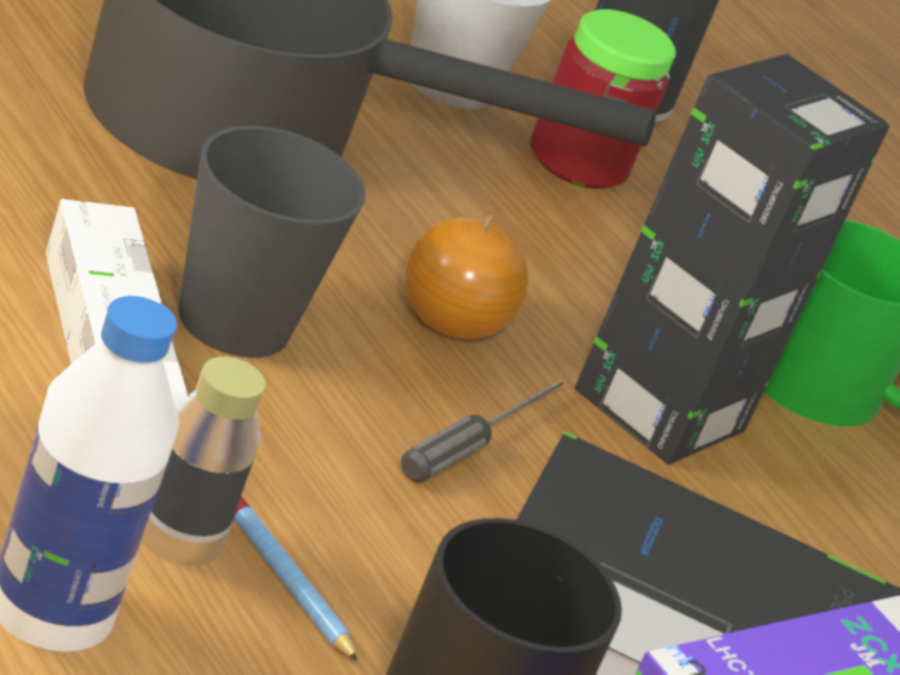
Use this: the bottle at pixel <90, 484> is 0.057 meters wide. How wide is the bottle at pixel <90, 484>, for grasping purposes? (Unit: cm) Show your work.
Physical size ≈ 5.7 cm (as stated)
There's nothing to calculate: the width is 5.7 cm.
